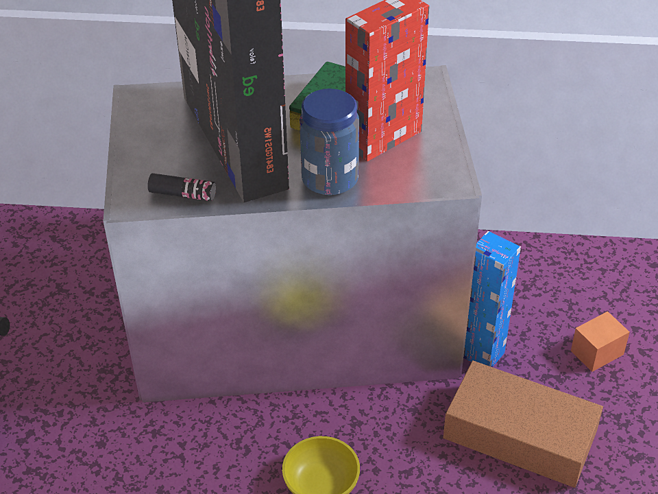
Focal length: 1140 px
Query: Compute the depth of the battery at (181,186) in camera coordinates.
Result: Measured from the camera, the battery at (181,186) is 47.6 inches away.
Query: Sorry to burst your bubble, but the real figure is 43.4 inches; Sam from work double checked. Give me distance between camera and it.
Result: The camera is separated from the battery at (181,186) by 43.4 inches.
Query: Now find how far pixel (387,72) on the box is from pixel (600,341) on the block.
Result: Going straight from pixel (600,341) on the block to pixel (387,72) on the box covers 16.7 inches.
